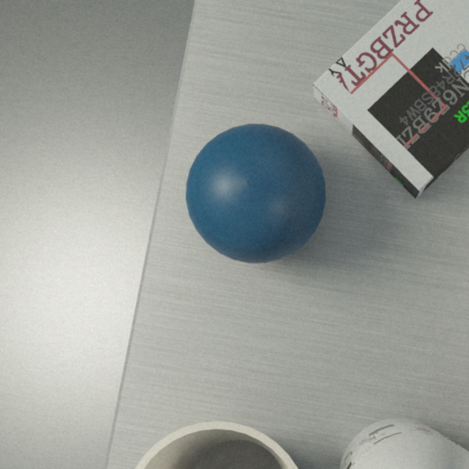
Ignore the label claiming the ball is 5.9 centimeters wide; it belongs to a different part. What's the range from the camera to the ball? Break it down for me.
Physical size ≈ 6.5 cm
Edges: (185, 193), (325, 193)
Size in pixels = 325 − 185 = 140 px
Focal length ≈ 1110 px
Depth = focal length × physical size ÷ size in pixels = 1110 × 6.5 ÷ 140 = 51.5 cm
